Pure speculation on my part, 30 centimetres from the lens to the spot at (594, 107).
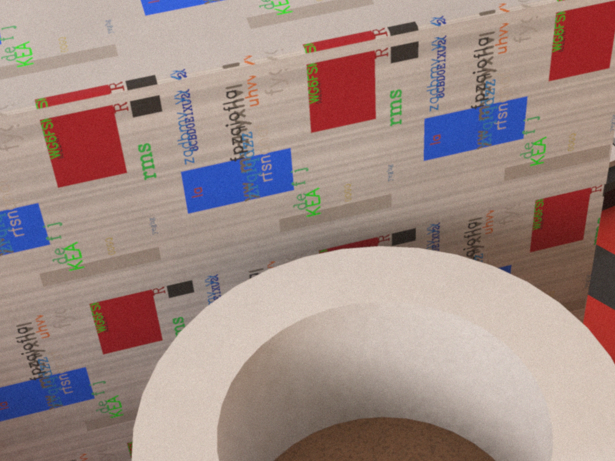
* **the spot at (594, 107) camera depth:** 32.7 centimetres.
